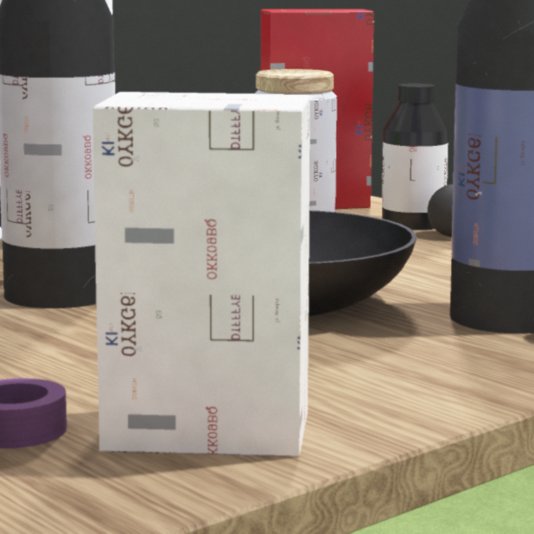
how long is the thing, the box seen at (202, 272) Roughly 16.9 centimetres at its longest.
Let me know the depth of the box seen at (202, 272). Approximately 64.5 centimetres.
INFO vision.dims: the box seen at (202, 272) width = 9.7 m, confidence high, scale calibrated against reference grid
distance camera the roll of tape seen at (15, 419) Estimated at 66.5 centimetres.
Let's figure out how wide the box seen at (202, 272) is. About 9.7 centimetres, going by the photo. Is 9.7 m a typo?
